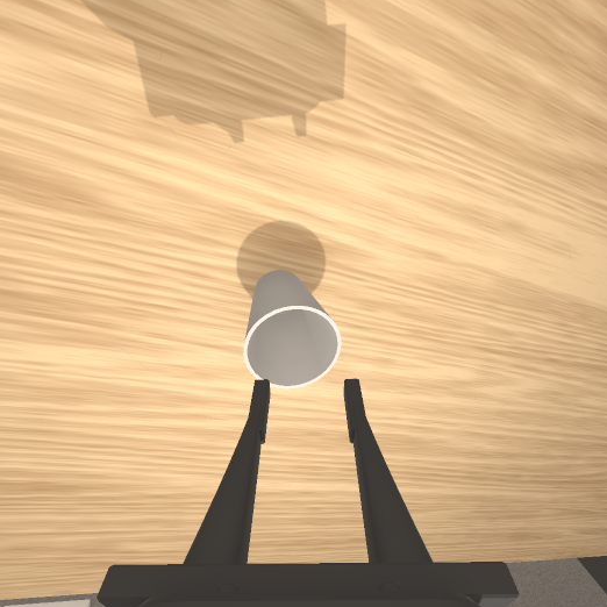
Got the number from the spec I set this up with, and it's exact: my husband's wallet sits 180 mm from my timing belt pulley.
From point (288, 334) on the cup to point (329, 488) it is 337 mm.
